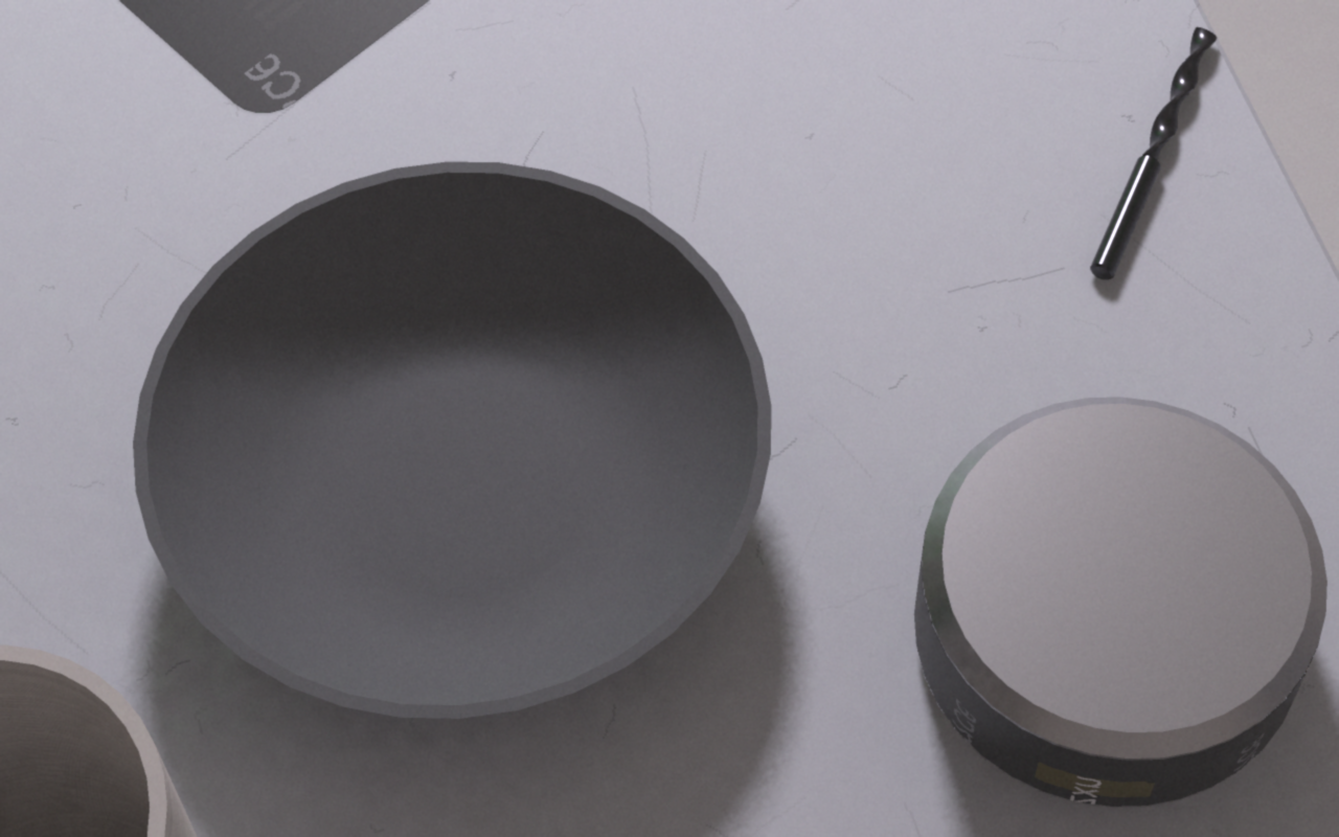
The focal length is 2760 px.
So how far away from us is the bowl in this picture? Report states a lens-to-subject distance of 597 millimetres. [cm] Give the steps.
Depth = 59.7 cm, as given
There's nothing to calculate: the depth is 59.7 cm.
